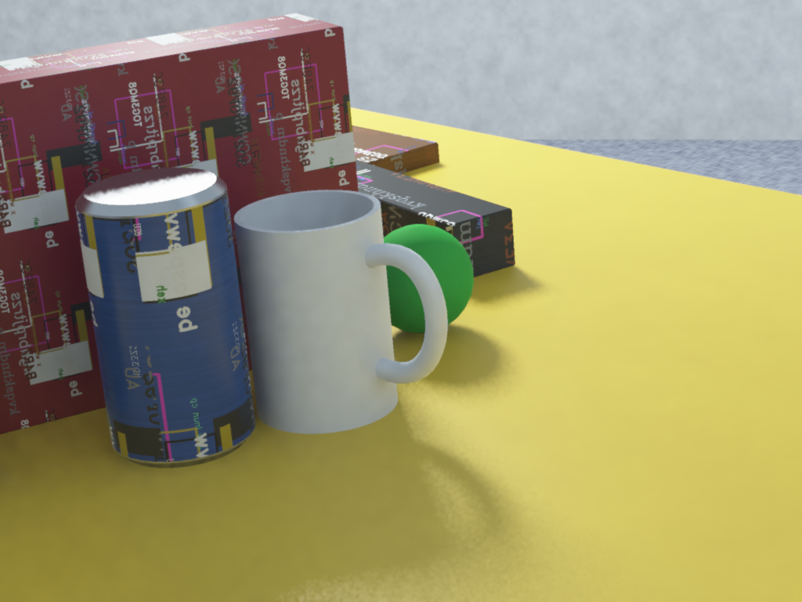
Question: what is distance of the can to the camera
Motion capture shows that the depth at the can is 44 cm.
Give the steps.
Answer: Distance = 44.0 cm (given)
Answer: 44.0 cm
